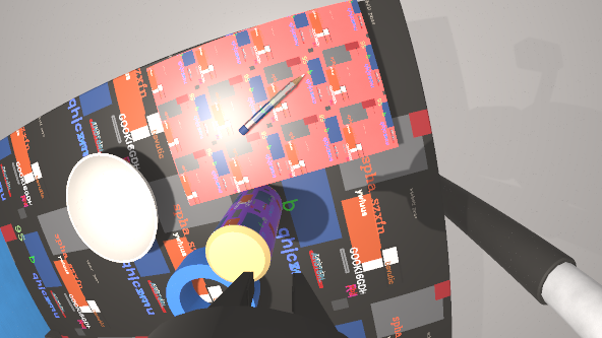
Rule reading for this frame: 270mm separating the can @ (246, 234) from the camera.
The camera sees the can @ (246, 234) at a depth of 270mm.
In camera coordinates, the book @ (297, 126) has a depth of 374mm.
